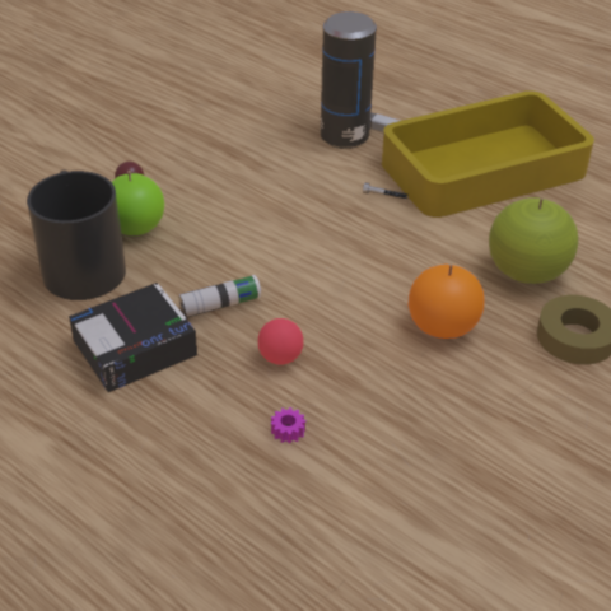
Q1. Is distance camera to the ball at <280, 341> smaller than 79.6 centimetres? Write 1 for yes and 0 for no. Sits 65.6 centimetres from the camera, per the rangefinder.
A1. 1

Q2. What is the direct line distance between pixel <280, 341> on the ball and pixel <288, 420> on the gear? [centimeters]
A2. 5.2 centimetres

